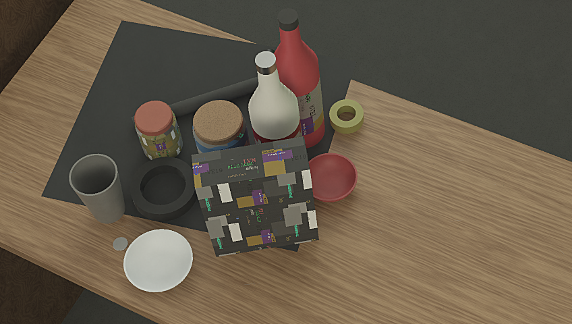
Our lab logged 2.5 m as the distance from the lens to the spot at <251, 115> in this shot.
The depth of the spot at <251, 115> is 2.5 m.
